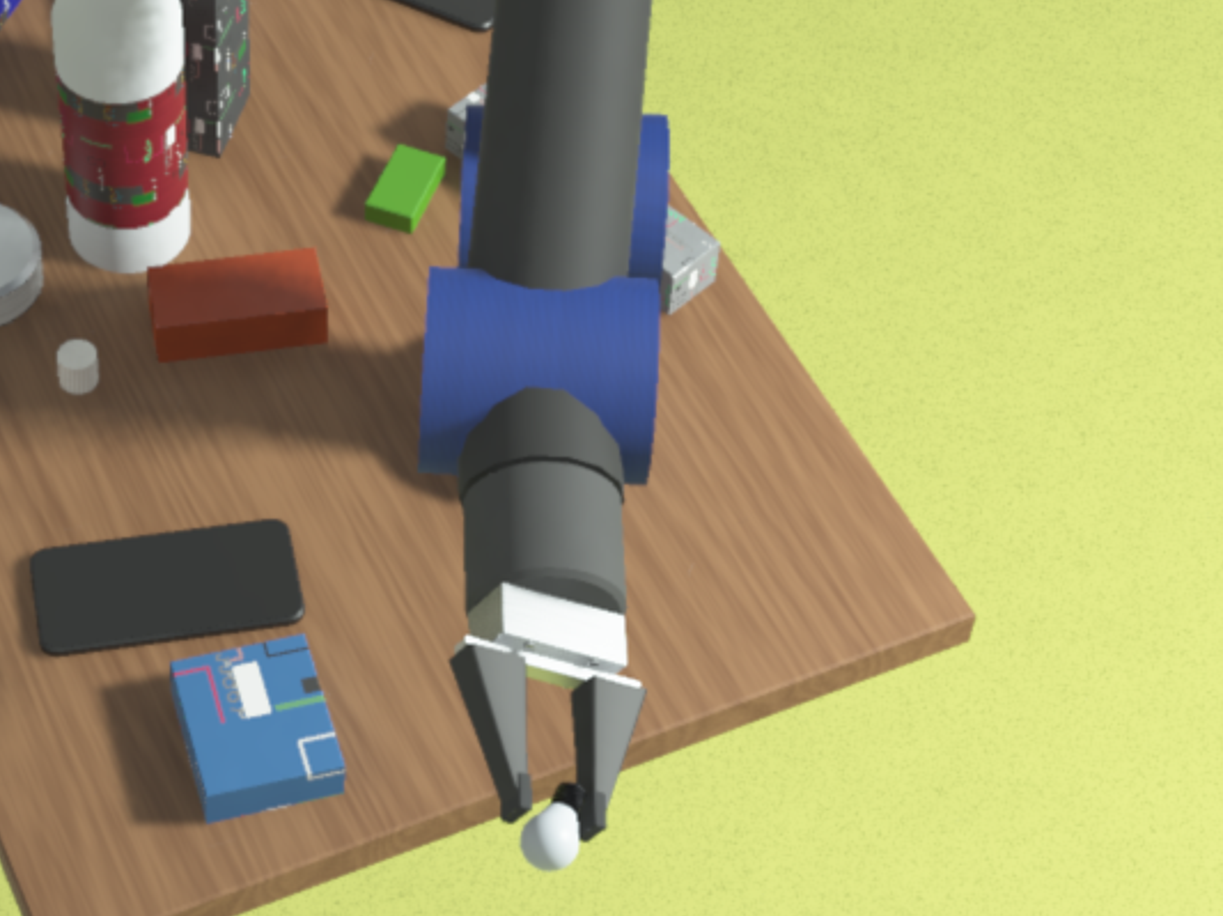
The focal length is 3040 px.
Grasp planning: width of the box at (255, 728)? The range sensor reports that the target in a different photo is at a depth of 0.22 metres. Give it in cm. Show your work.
Distance from the camera ≈ 163.6 cm
Edges: (187, 743), (326, 712)
Size in the image = √((326 - 187)² + (743 - 712)²) = 142 px
True size = distance from the camera × size in the image / focal length = 163.6 × 142 / 3040 = 7.6 cm
